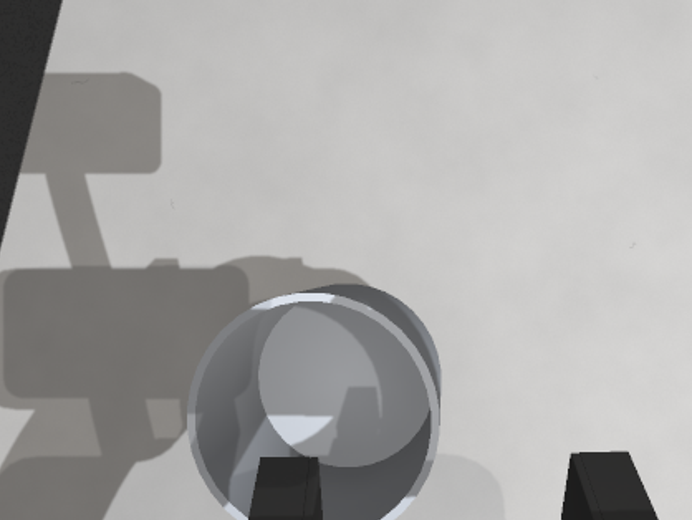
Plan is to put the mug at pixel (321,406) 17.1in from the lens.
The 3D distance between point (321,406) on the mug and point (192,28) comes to 7.6in.
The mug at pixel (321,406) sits 13.4in from the camera.
